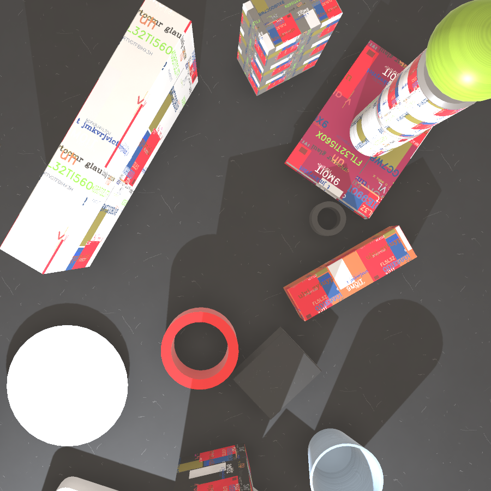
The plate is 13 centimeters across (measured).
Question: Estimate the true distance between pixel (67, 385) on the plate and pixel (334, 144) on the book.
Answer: It comes to 39.2 centimeters.

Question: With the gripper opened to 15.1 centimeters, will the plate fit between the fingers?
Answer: Yes.

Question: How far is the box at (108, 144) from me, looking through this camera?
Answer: 40.4 centimeters.

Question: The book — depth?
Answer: It's 53.8 centimeters away.

